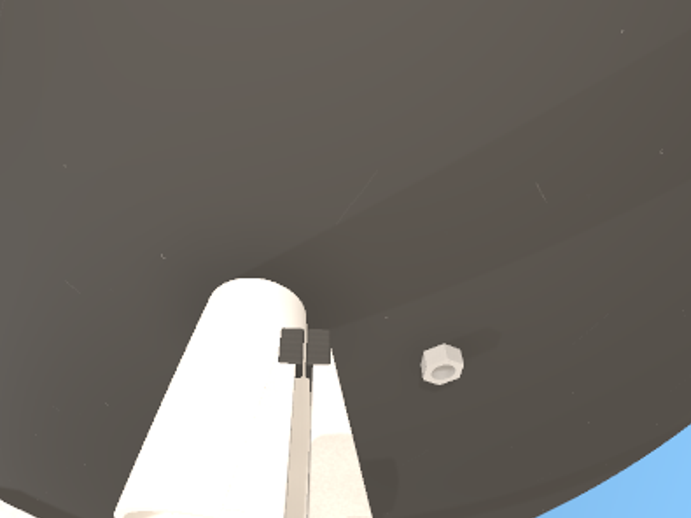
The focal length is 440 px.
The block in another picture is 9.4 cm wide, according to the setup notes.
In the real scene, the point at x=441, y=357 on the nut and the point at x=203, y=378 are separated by 11.8 cm, point to point.
